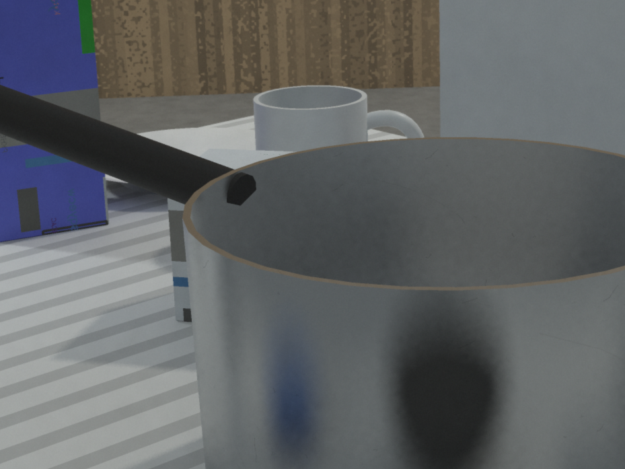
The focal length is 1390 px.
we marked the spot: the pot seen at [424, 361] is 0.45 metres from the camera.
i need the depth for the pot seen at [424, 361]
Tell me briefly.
From what you told me, 0.45 metres.
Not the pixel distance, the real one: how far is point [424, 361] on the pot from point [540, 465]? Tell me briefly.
I get 0.056 metres.
